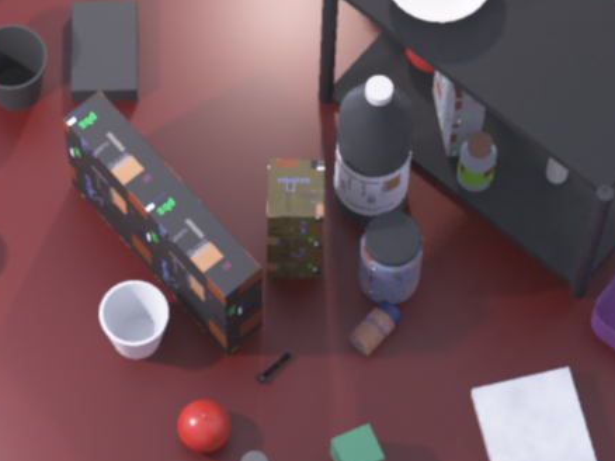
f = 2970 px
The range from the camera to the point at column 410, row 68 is 3.7 m.
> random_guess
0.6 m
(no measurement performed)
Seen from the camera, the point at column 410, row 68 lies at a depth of 3.7 m.
